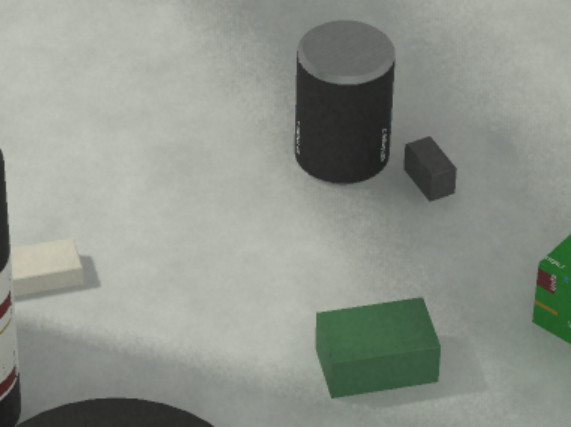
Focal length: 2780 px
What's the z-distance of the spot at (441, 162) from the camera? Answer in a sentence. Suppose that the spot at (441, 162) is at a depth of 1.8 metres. Relative to the camera, the spot at (441, 162) sits at a depth of 1.8 metres.
